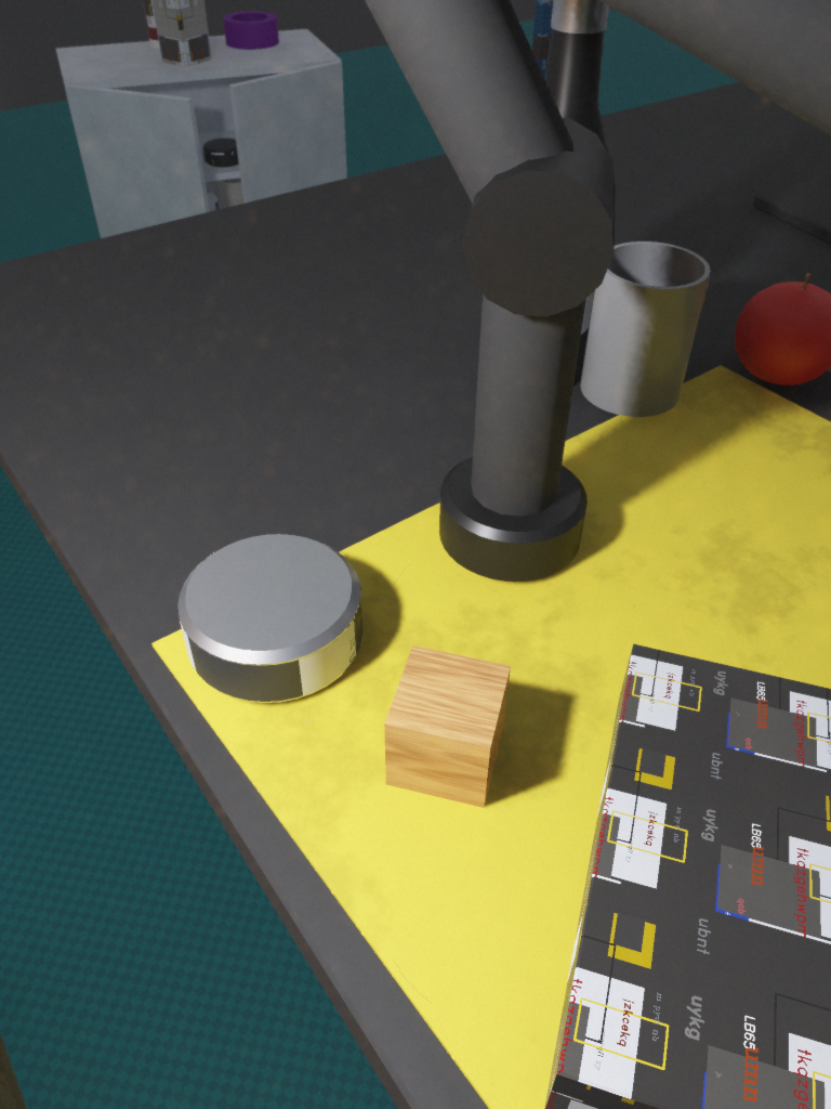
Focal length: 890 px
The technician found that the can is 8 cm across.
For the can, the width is 8 cm.
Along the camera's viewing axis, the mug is 54 cm out.
